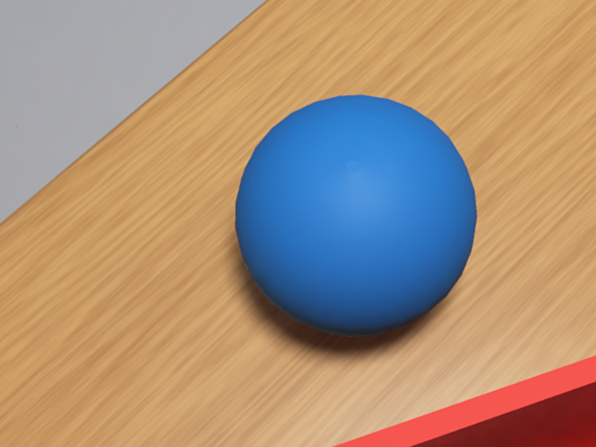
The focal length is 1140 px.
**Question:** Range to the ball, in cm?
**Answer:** 28.3 cm.

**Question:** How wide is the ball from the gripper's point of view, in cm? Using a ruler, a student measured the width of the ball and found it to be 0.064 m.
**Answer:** 6.4 cm.

